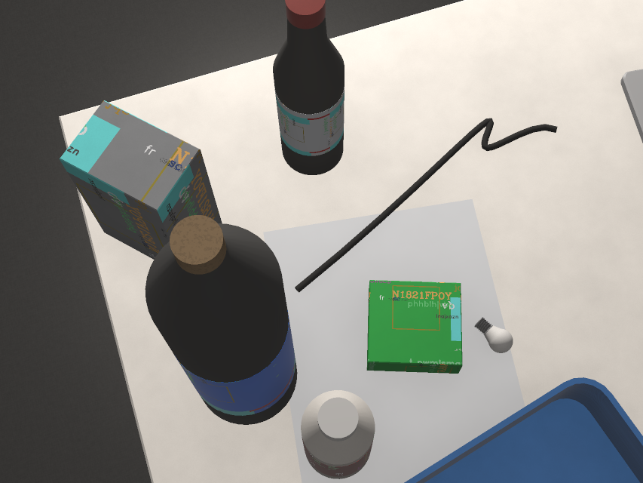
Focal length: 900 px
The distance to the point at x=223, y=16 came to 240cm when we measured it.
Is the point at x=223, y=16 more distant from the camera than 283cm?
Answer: no
